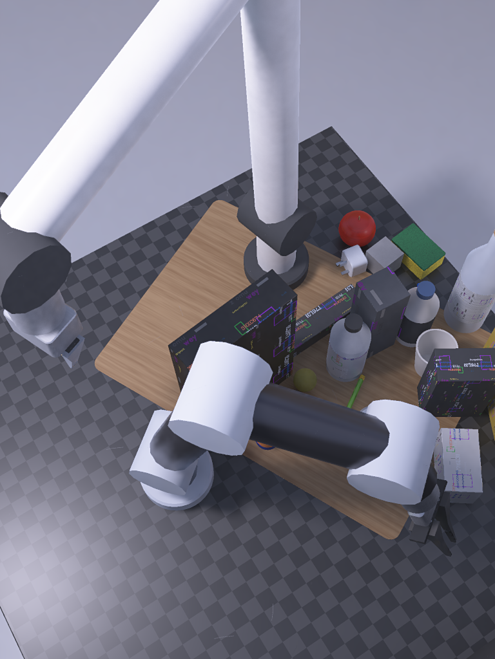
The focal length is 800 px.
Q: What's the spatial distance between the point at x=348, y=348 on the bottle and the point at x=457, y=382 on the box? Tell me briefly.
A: Roughly 18.7 centimeters in a straight line.
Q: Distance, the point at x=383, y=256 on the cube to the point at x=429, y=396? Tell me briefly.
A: Somewhere around 30.9 centimeters.
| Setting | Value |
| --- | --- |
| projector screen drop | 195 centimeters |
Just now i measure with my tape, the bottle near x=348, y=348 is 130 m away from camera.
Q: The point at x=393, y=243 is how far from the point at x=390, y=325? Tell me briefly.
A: ~22.7 centimeters
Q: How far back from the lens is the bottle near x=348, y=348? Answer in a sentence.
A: That 130 m doesn't fit this picture. I'd estimate 134.5 centimeters.
